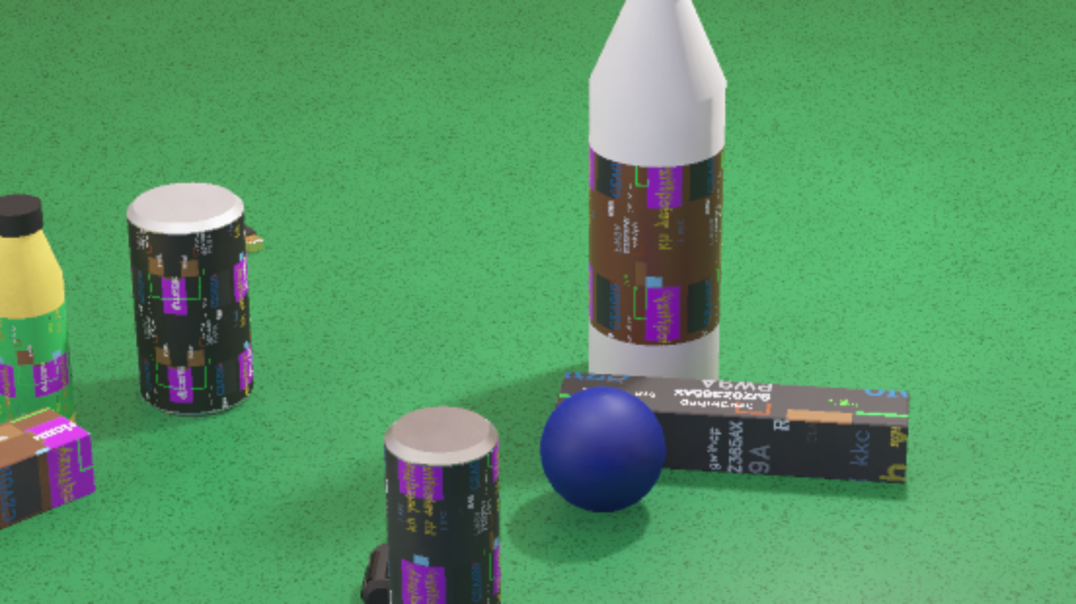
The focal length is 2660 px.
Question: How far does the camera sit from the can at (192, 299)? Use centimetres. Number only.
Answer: 150

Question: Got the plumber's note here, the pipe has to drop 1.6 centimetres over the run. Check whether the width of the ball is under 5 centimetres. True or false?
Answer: false

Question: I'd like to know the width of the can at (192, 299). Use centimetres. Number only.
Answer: 7

